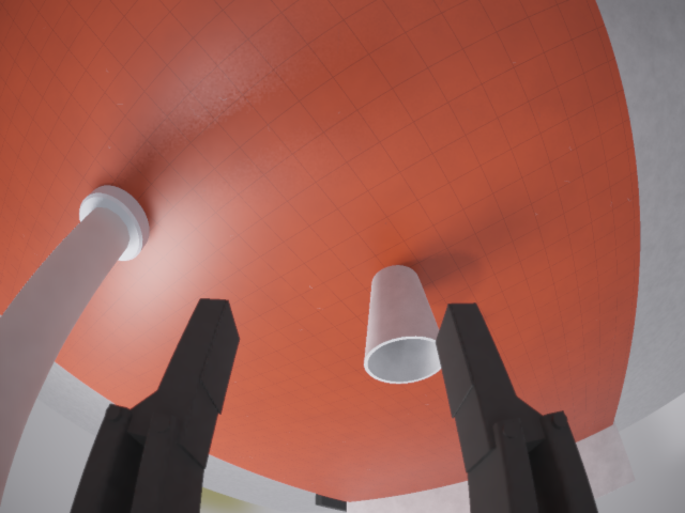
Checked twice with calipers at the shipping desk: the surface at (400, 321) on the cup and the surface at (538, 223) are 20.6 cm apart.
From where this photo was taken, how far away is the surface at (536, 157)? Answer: In camera coordinates, the surface at (536, 157) has a depth of 29.6 cm.
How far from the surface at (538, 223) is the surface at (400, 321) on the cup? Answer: Between the surface at (400, 321) on the cup and the surface at (538, 223), the distance is 20.6 cm.
